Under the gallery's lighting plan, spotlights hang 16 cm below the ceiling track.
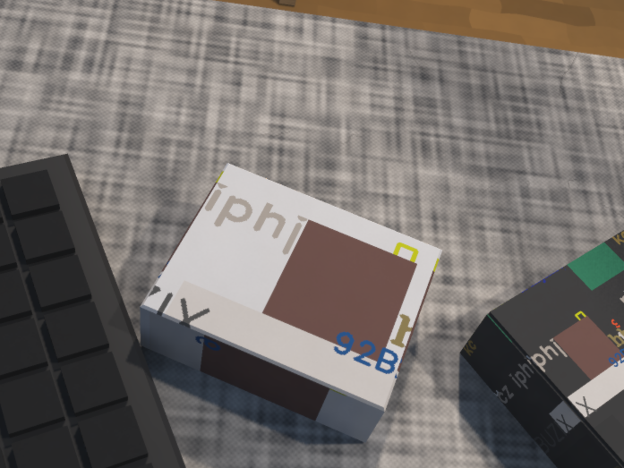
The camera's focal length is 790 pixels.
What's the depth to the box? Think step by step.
Actual span ≈ 8.0 cm
Edges: (176, 248), (407, 347)
Span in pixels = sqrt((407 - 176)^2 + (347 - 248)^2) = 251 px
Depth = focal length * actual span / span in pixels = 790 * 8.0 / 251 = 25.2 cm
